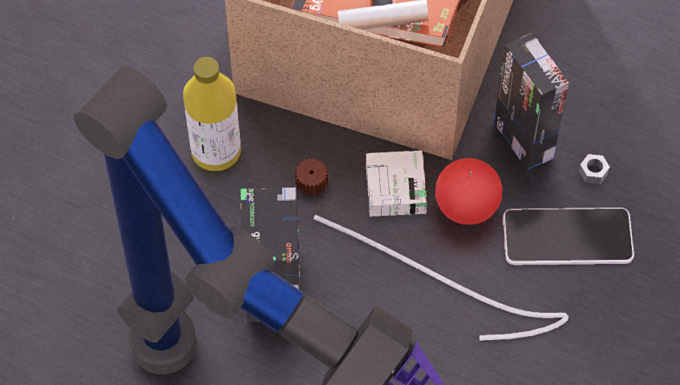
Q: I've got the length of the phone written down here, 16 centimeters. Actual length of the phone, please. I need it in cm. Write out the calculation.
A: True size ≈ 16.0 cm, as given
No estimate is needed, so the answer is 16.0 cm.
